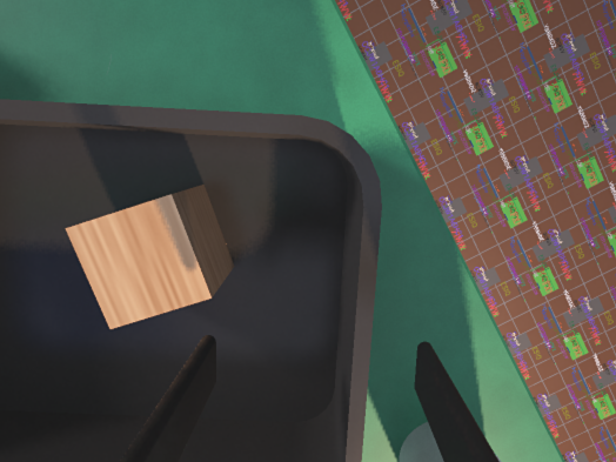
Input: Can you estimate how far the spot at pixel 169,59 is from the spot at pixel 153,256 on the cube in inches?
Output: Approx. 3.9 inches.
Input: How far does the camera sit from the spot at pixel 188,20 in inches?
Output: Approx. 7.5 inches.
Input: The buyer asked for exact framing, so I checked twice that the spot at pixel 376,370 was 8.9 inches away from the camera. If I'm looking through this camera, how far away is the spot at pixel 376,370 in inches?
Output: 8.9 inches.
